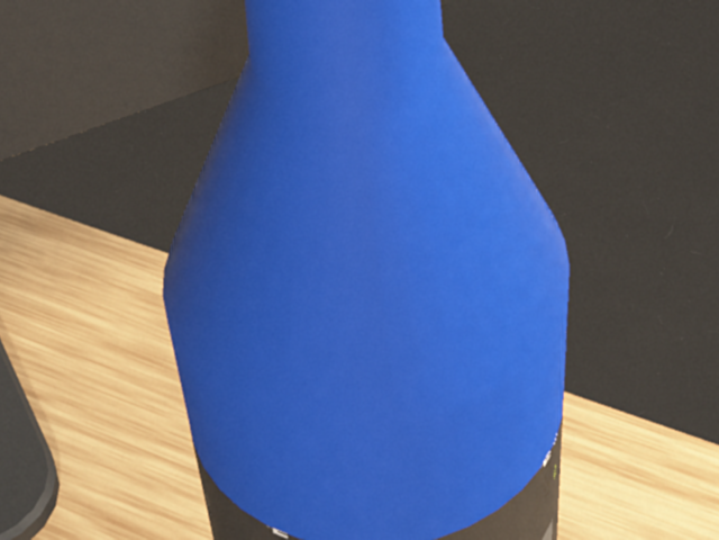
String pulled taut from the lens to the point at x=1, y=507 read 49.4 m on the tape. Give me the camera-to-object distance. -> That 49.4 m doesn't fit this picture. I'd estimate 49.4 cm.
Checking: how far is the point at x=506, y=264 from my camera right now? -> 28.3 cm from the camera.
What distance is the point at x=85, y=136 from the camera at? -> About 186 cm from the camera.
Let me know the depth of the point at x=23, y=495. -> 49.7 cm or so.
